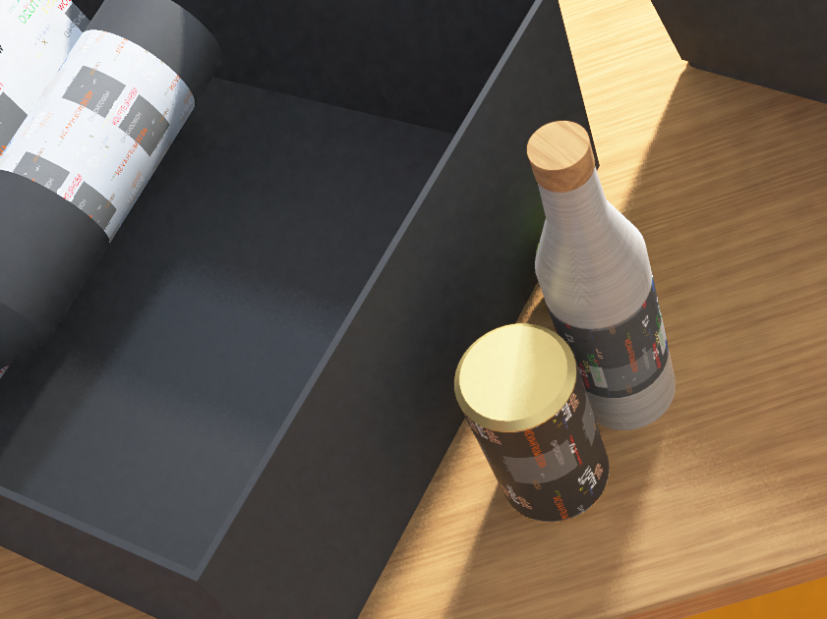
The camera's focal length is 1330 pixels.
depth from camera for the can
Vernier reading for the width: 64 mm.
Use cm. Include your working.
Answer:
Physical size ≈ 6.4 cm, as given
Edge pixels: (482, 450), (587, 397)
Apparent size = √((587 - 482)² + (450 - 397)²) = 118 px
Distance = focal length × physical size / apparent size = 1330 × 6.4 / 118 = 72.1 cm
